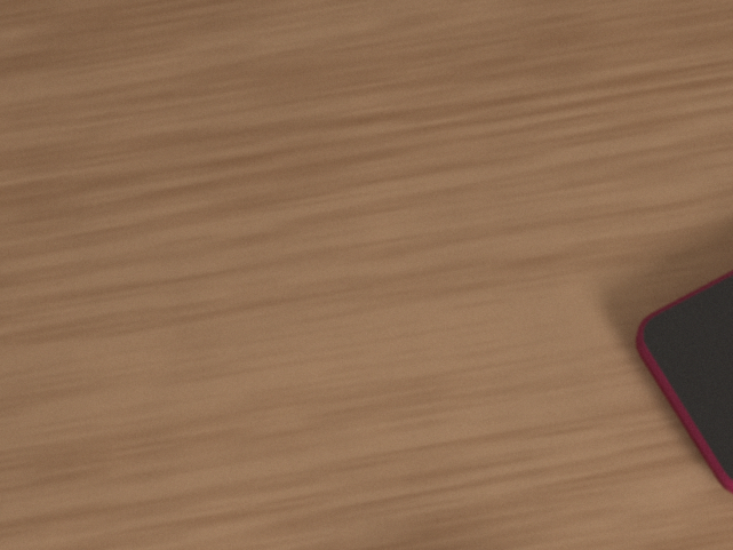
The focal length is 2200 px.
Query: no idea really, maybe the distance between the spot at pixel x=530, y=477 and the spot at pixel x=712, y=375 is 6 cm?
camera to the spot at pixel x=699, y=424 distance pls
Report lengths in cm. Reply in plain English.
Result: The camera is 71 cm from the spot at pixel x=699, y=424.
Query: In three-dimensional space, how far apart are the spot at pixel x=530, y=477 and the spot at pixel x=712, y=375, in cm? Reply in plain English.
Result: 7 cm or so.
